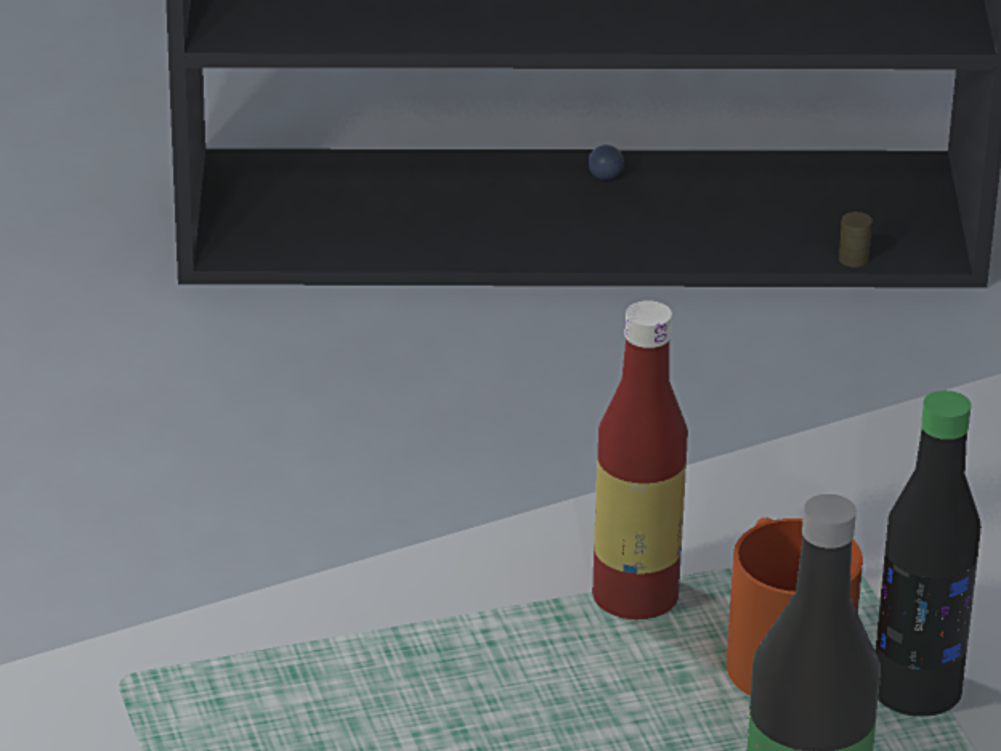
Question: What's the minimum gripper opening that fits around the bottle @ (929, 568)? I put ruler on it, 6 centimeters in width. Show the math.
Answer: Actual span = 6.0 cm (as stated)
There's nothing to calculate: the width is 6.0 cm.
